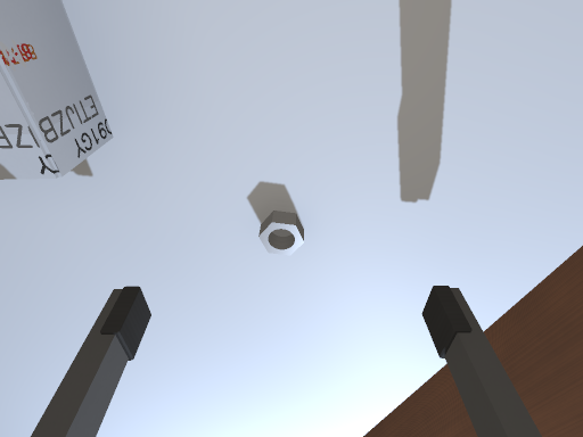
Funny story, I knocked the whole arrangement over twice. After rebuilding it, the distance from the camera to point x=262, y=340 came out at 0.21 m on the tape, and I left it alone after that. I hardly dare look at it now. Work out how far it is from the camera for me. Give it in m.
0.21 m
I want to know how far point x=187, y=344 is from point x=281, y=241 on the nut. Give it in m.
~0.116 m
